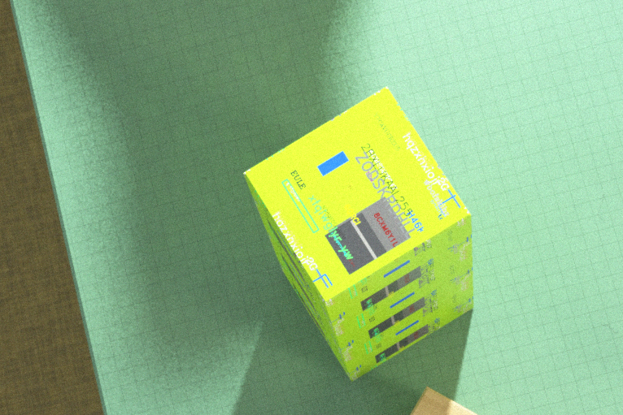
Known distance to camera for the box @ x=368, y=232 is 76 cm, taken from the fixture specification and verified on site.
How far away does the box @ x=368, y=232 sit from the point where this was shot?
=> 76 cm
